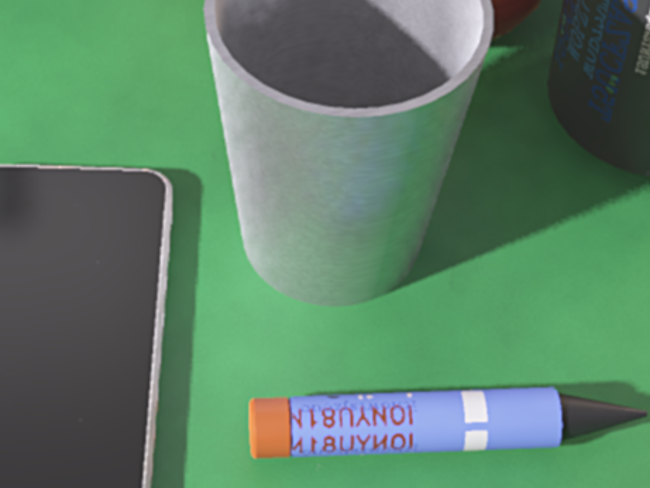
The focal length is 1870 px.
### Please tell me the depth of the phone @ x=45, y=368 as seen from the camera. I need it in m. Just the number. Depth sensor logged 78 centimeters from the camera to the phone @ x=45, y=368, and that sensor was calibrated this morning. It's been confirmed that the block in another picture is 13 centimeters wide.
0.78

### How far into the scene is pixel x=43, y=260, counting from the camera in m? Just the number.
0.815

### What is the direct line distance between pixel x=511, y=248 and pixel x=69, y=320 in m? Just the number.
0.201

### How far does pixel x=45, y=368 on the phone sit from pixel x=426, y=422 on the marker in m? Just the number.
0.16

